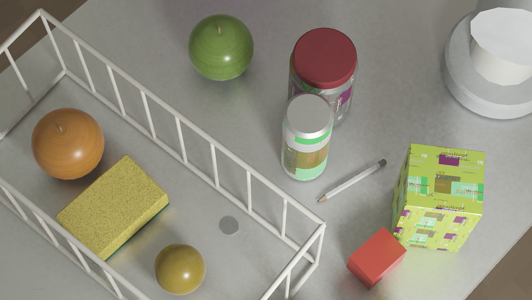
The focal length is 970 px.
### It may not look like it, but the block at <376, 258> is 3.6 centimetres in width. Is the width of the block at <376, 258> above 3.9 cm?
No

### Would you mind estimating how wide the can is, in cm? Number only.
4.5

